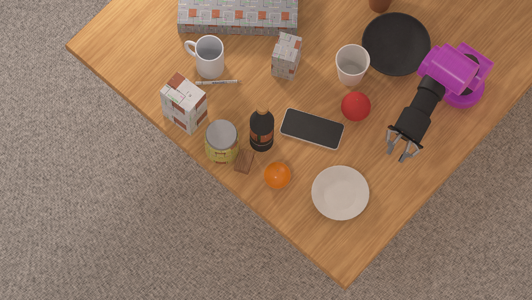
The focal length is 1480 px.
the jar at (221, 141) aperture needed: 8 centimetres
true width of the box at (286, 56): 7 centimetres
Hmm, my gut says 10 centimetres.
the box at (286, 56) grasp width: 7 centimetres
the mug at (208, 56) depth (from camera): 380 centimetres
